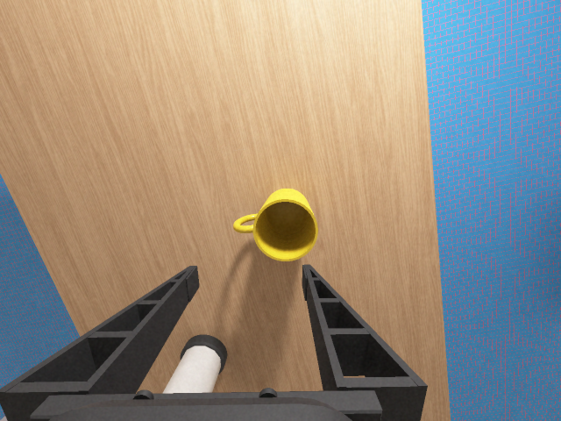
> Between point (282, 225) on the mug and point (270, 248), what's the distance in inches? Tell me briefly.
Straight-line distance, point (282, 225) on the mug to point (270, 248): 3.6 inches.
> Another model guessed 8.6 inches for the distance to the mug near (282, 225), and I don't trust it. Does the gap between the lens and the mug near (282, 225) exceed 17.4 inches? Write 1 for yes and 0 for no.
0
